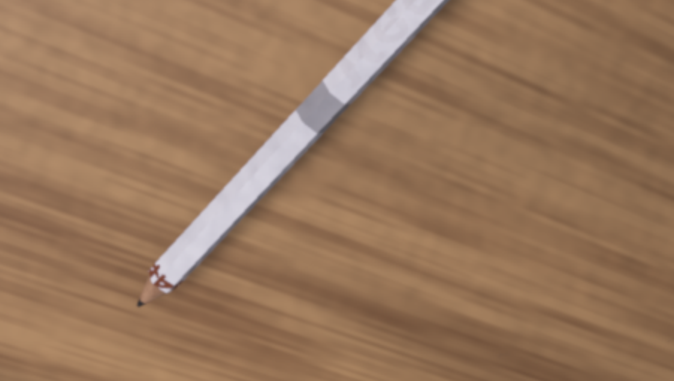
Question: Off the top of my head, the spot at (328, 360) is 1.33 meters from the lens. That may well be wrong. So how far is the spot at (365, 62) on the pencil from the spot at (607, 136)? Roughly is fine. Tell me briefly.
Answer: Just about 0.06 meters.

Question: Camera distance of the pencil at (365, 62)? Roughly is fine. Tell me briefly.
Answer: 0.15 meters or so.

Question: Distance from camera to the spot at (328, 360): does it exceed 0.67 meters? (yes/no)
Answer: No

